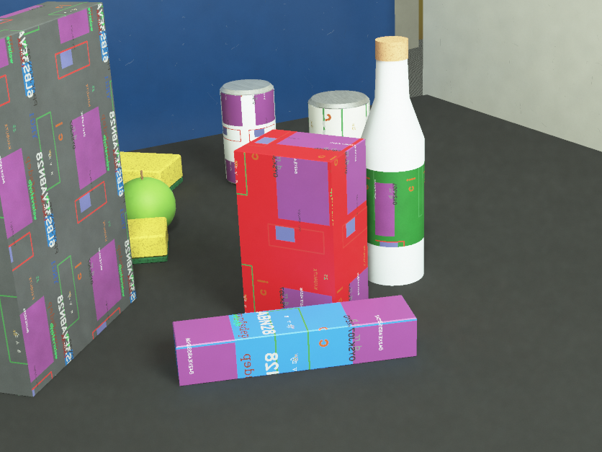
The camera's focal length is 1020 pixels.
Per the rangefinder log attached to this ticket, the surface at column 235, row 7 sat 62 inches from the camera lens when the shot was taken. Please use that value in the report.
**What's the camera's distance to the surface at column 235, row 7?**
62 inches.

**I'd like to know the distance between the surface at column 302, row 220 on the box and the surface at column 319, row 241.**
0.9 inches.

